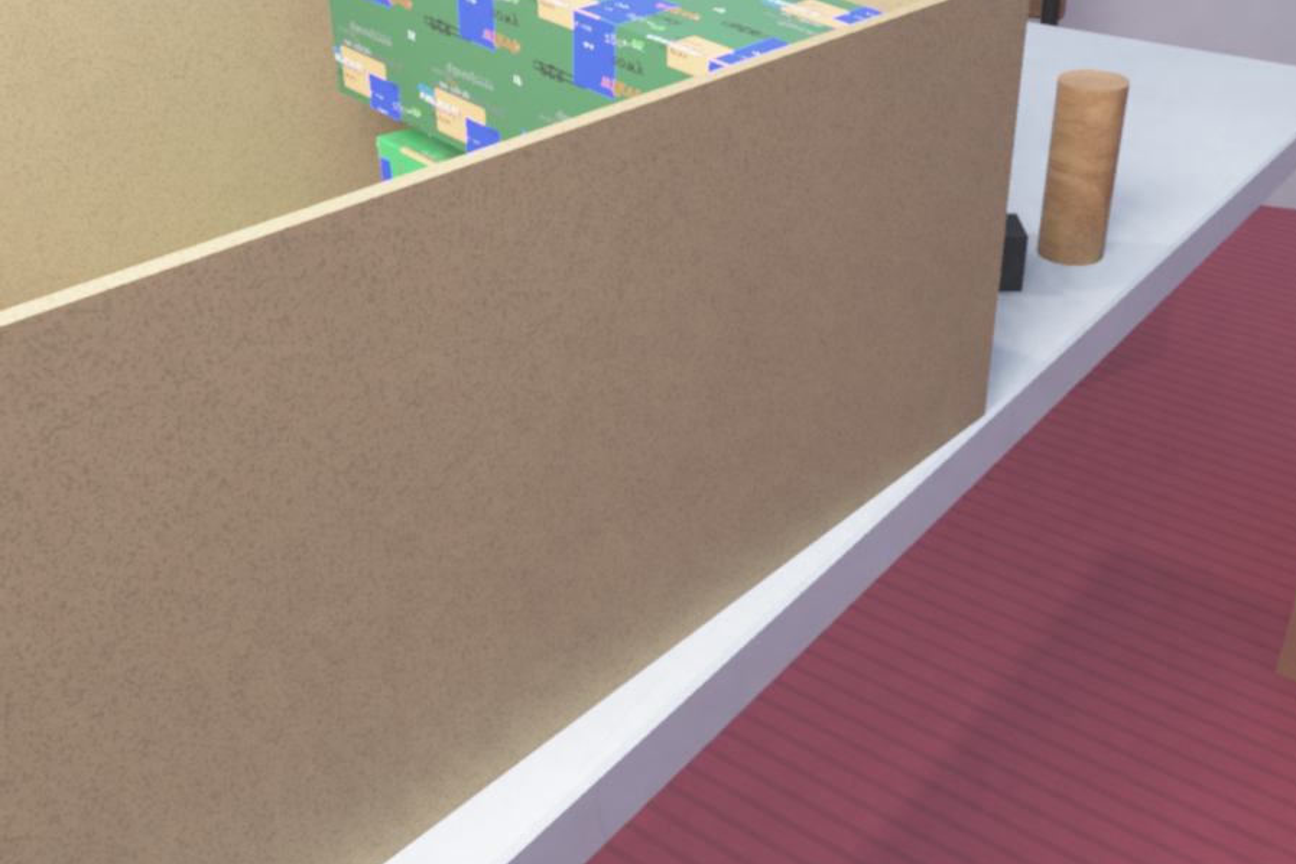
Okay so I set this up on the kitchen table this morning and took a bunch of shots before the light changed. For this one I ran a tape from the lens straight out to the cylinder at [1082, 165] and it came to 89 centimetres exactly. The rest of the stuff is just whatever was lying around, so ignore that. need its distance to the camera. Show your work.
Depth ≈ 89.0 cm, as given
Answer: 89.0 cm
